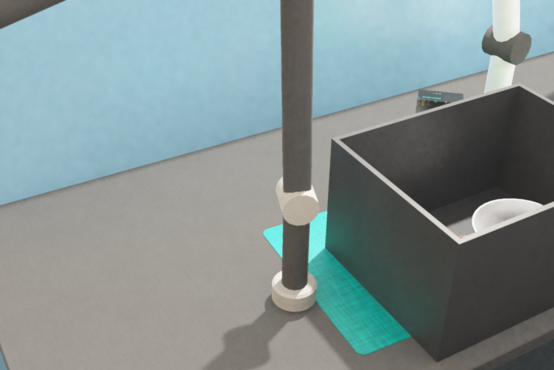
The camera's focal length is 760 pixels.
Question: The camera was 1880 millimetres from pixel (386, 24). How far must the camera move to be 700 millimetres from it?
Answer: 1180 millimetres

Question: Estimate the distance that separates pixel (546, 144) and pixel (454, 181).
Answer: 196 millimetres

